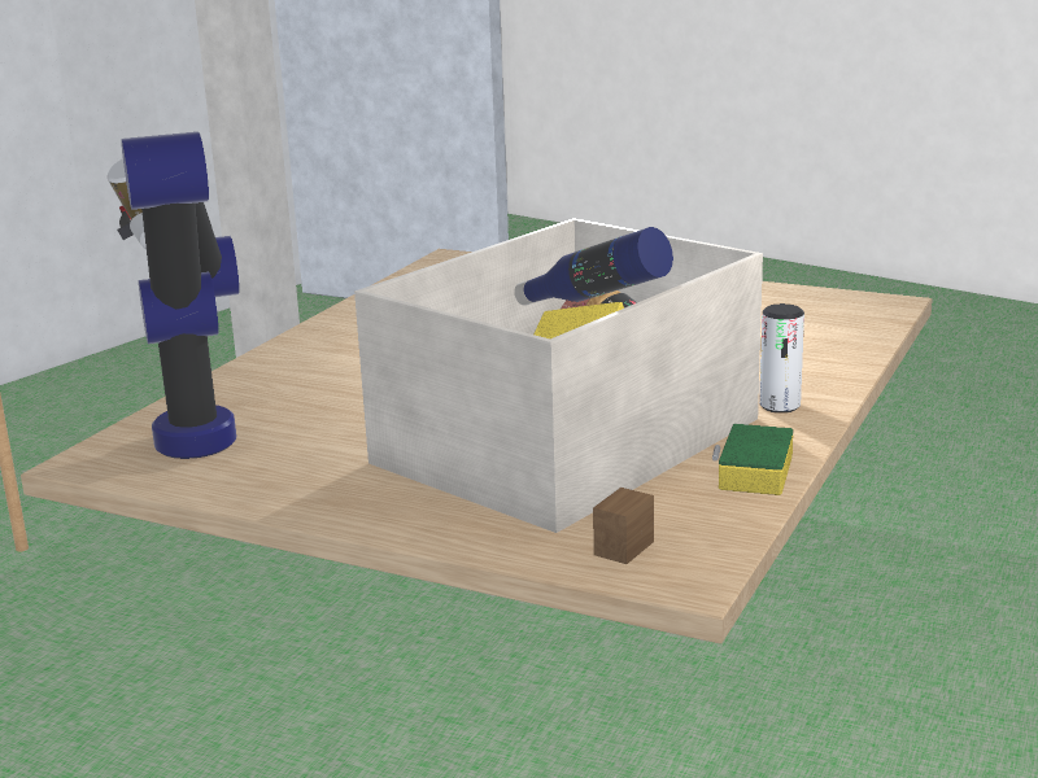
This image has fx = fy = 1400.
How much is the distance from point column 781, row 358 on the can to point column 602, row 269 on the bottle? 0.29 m
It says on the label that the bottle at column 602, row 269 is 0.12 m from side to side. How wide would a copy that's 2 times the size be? 0.24 m
